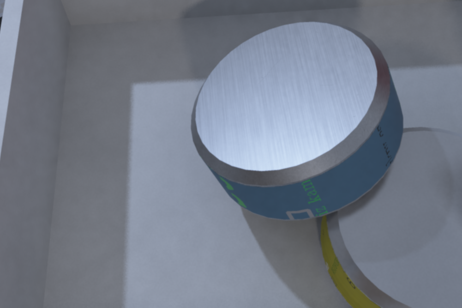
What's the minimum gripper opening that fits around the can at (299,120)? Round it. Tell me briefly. 8 cm, roughly.
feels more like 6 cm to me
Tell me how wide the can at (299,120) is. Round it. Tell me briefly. roughly 8 cm
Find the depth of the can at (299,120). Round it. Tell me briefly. Close to 25 cm.
